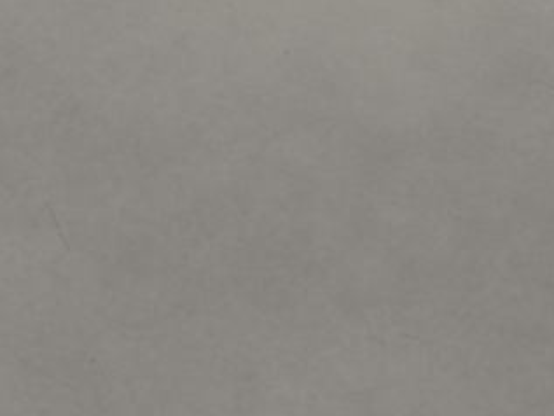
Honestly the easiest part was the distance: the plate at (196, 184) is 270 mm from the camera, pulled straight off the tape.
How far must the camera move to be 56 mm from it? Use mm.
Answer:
That comes to 214 mm.
